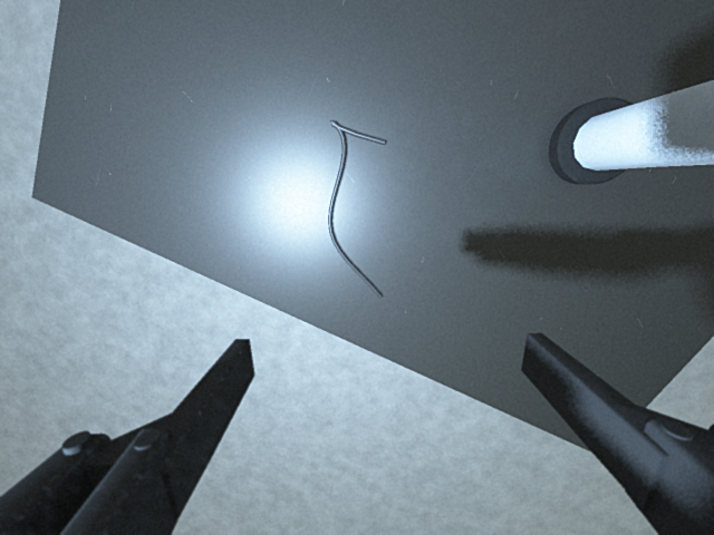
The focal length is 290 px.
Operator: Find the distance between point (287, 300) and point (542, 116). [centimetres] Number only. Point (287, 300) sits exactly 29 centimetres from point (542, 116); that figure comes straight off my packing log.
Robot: 29
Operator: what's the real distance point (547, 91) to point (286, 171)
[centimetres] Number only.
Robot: 23.4
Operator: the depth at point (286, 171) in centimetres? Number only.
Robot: 27.3
